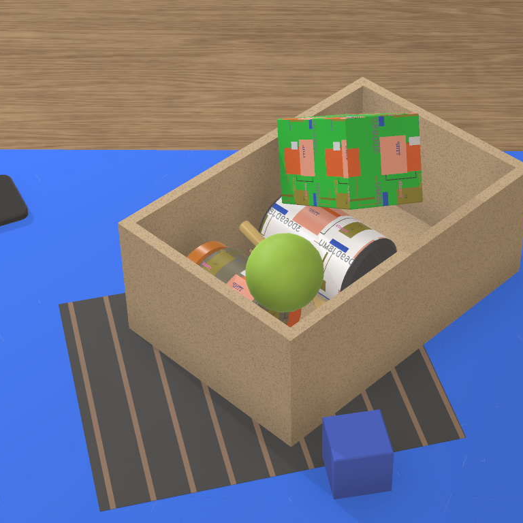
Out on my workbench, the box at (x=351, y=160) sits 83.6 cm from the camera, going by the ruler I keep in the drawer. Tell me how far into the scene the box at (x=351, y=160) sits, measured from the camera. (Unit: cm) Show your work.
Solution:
Distance from the camera = 83.6 cm (as stated)
Answer: 83.6 cm
